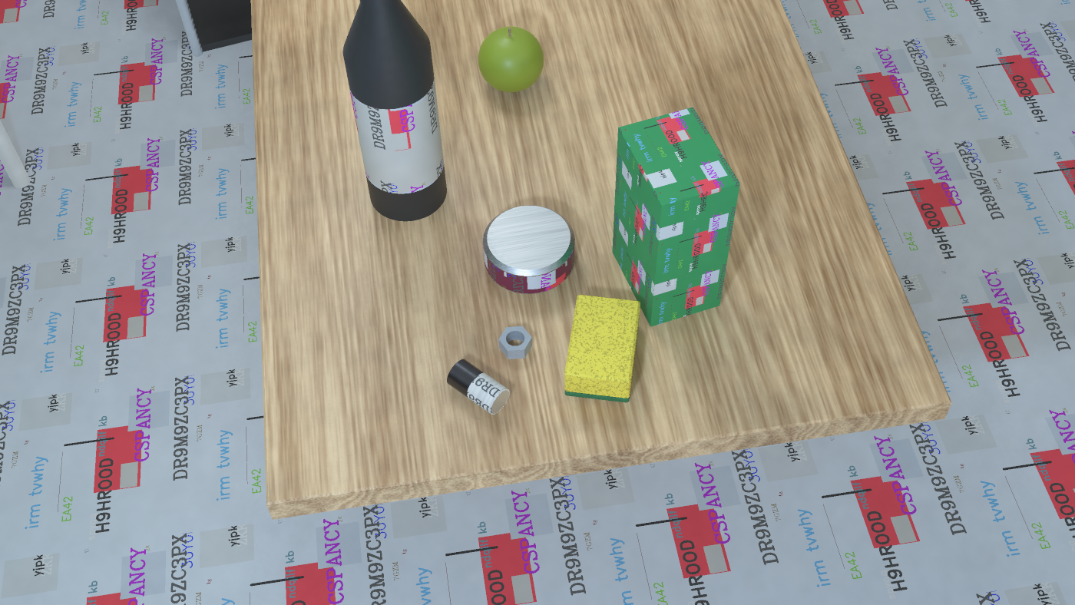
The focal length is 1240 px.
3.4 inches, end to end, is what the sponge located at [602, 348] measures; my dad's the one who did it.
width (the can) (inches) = 3.1
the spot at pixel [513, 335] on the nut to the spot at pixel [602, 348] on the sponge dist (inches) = 3.3
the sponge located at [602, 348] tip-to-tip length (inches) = 3.4
